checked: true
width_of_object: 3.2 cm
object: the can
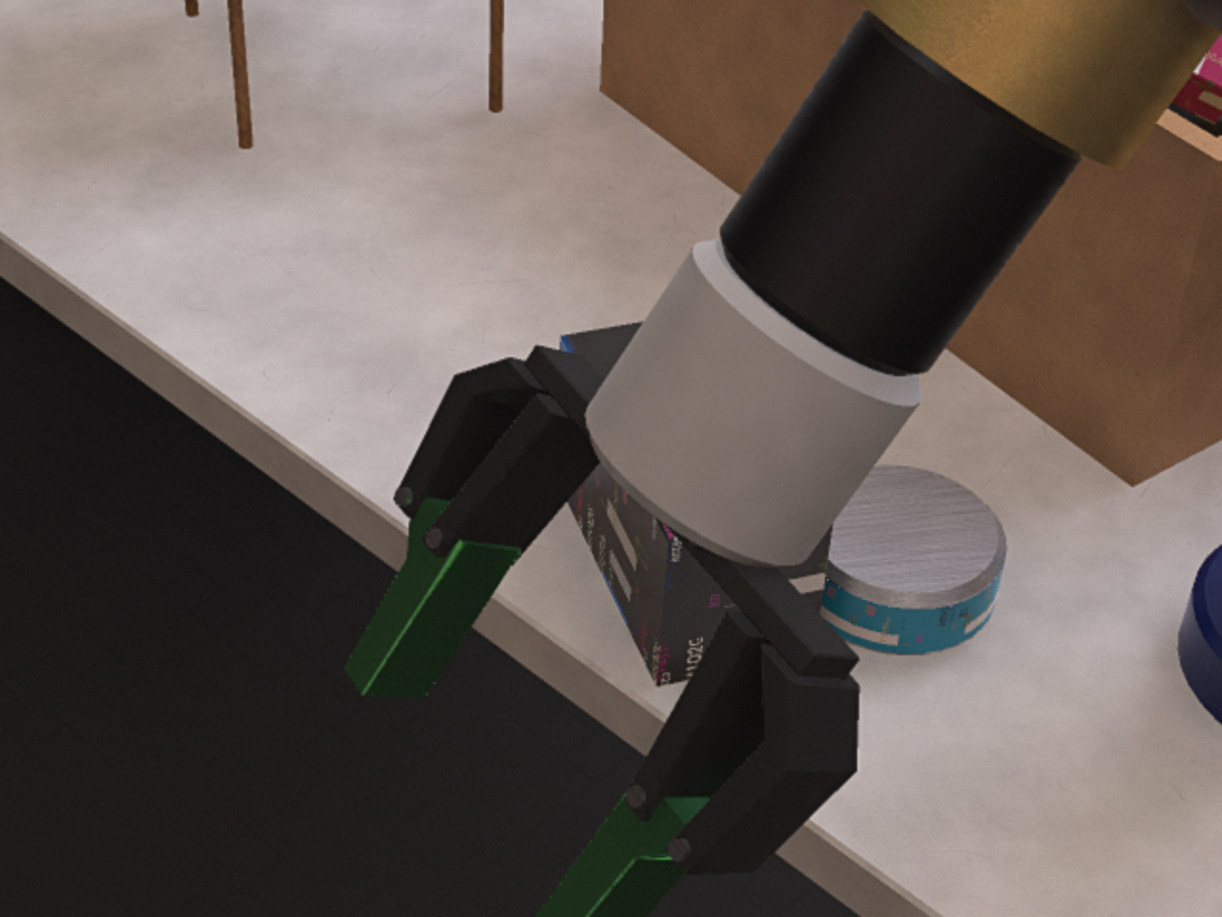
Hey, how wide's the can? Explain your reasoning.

Actual size ~ 3.2 cm (from the question)
So the width is 3.2 cm.
